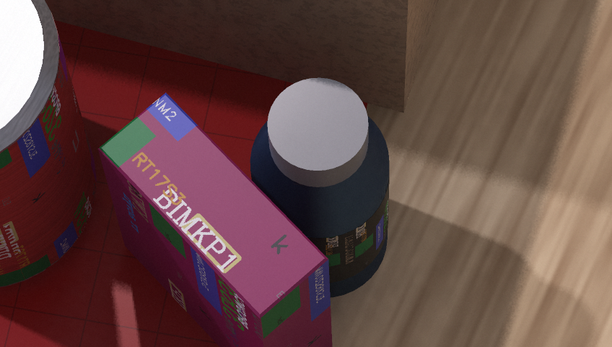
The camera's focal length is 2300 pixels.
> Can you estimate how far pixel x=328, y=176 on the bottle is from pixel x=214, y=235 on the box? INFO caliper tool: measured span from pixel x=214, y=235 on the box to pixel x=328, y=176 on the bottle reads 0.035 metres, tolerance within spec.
0.035 metres
